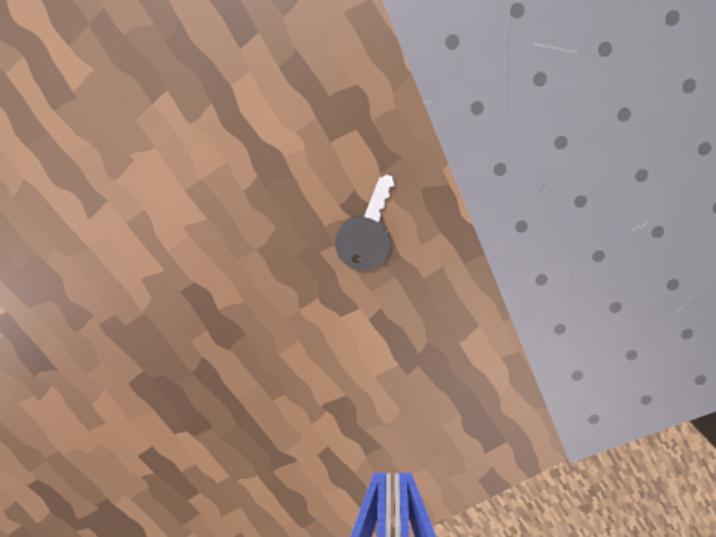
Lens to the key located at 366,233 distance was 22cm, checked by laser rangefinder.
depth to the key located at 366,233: 22cm
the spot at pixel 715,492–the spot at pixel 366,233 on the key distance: 153.2cm
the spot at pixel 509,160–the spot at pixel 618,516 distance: 145.1cm
